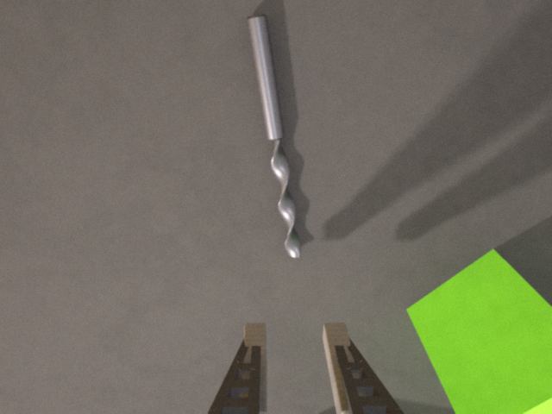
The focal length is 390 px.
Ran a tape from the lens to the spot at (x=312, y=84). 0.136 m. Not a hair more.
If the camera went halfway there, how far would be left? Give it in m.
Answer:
0.068 m.
